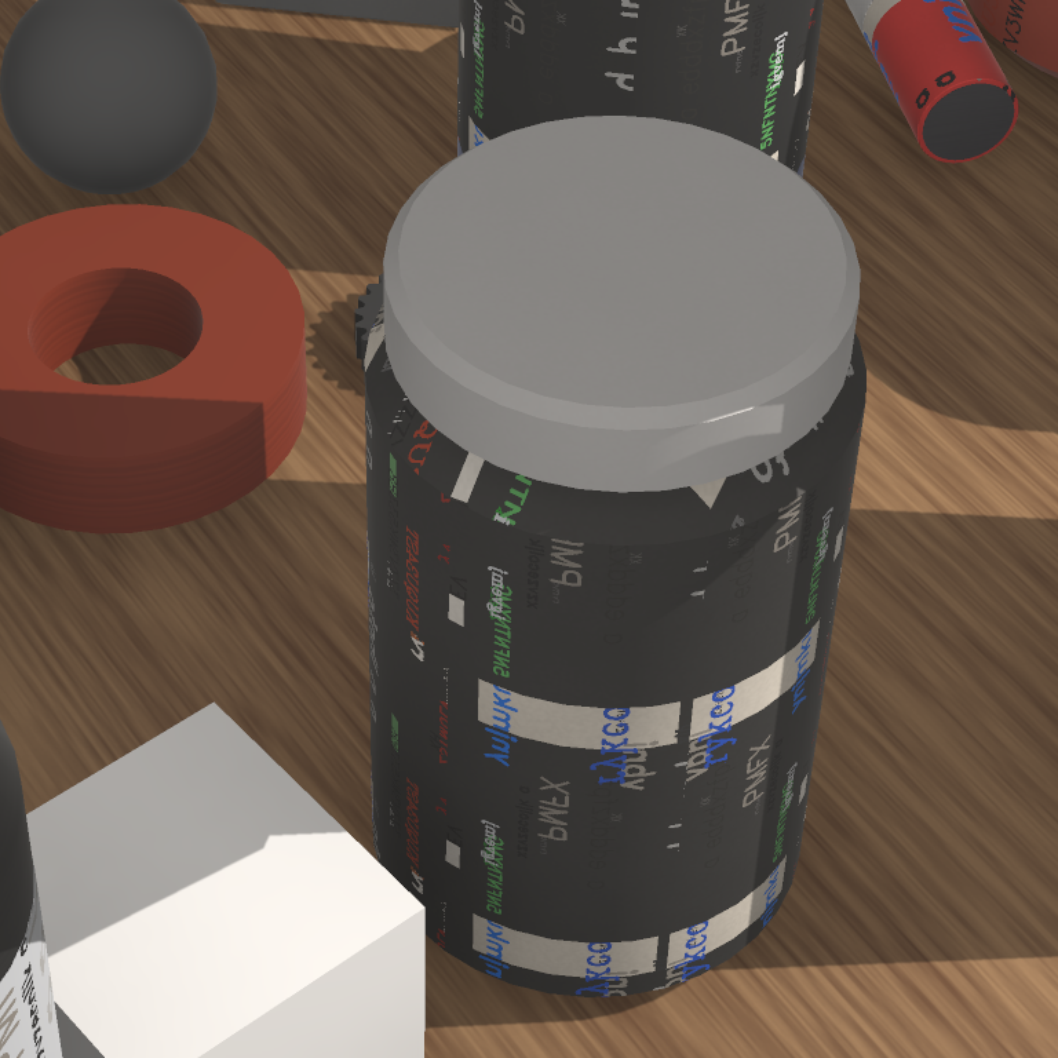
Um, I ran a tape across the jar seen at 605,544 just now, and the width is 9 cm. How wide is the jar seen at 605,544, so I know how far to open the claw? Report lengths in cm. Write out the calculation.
True span ≈ 9.0 cm (your figure)
Answer: 9.0 cm
